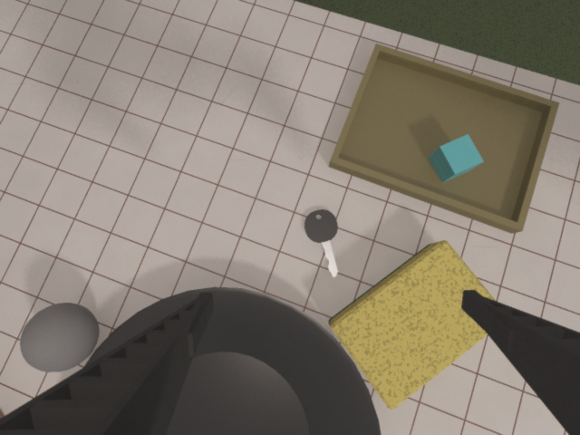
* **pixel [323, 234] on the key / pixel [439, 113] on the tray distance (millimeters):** 128
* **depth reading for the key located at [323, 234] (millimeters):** 248
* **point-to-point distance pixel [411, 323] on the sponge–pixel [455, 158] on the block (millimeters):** 113
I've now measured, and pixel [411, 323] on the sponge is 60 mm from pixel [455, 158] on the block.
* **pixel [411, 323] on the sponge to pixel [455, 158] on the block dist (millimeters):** 60
